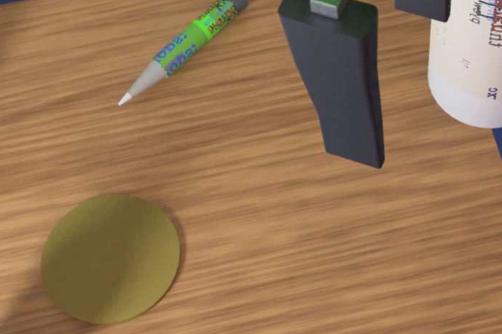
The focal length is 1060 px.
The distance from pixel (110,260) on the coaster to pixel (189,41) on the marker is 6.8 in.
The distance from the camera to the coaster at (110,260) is 28 in.
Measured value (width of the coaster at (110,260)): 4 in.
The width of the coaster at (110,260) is 4 in.
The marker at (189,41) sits 33.4 in from the camera.
